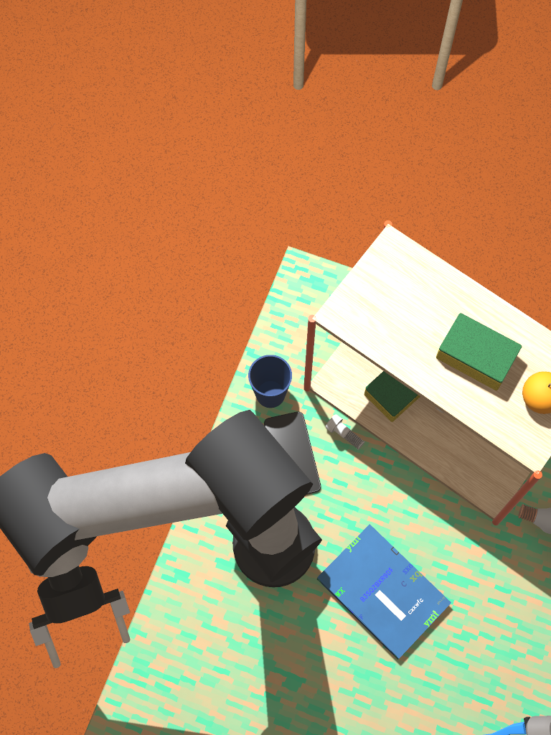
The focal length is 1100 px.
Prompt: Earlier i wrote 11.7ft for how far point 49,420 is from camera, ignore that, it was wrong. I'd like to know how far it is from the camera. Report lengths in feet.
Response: The camera sees point 49,420 at a depth of 8.9ft.

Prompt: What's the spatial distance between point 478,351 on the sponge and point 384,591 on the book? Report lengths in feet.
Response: Measured in 3D, the distance from point 478,351 on the sponge to point 384,591 on the book is 1.5ft.

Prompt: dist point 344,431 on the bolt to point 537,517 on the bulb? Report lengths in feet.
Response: From point 344,431 on the bolt to point 537,517 on the bulb it is 1.2ft.

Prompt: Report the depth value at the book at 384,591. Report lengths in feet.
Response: The range from the camera to the book at 384,591 is 6ft.

